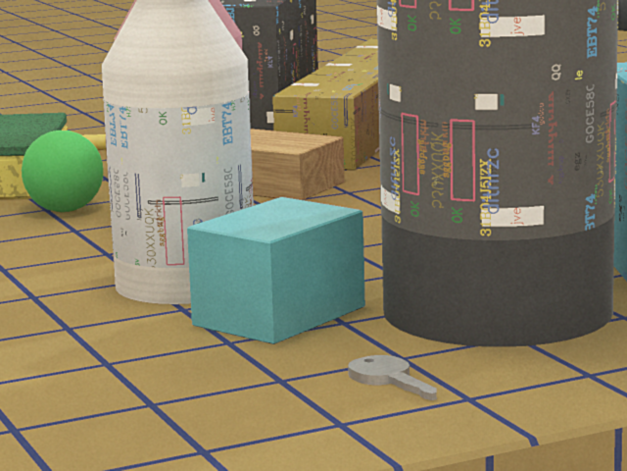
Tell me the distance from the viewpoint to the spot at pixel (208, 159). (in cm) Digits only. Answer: 67.4
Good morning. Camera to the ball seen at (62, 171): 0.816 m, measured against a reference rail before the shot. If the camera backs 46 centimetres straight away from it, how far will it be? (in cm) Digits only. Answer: 127.6
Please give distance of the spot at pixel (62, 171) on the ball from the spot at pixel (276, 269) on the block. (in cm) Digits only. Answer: 22.1
